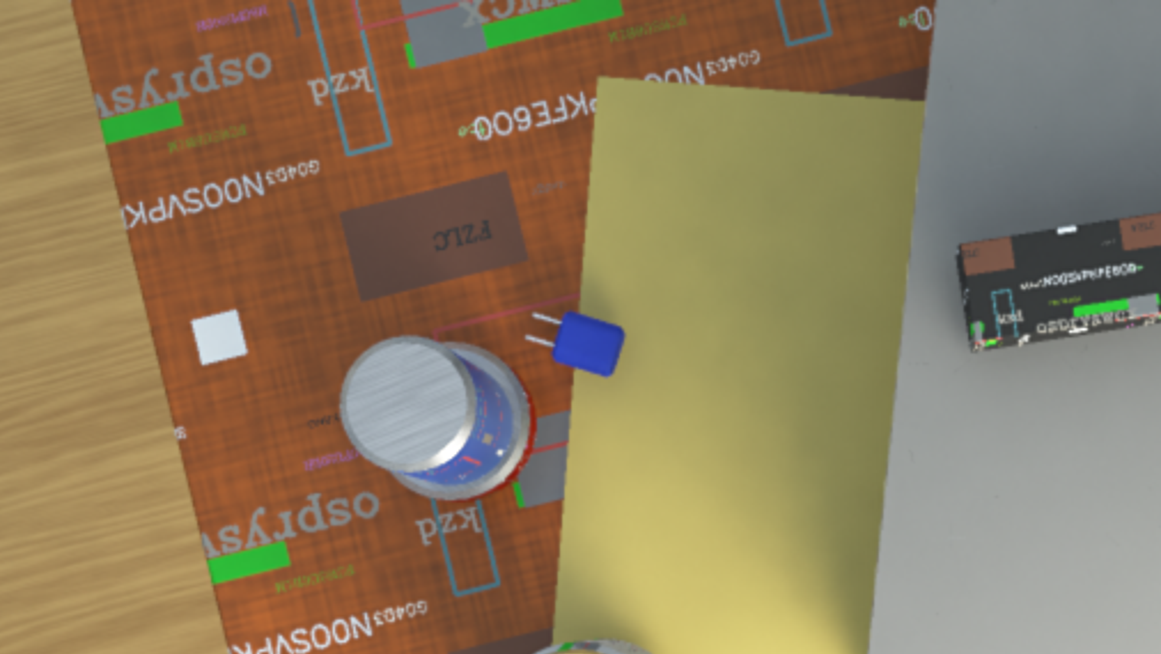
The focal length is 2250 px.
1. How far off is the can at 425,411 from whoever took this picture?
108.4 cm.
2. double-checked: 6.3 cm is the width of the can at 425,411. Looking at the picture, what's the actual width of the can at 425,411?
6.3 cm.
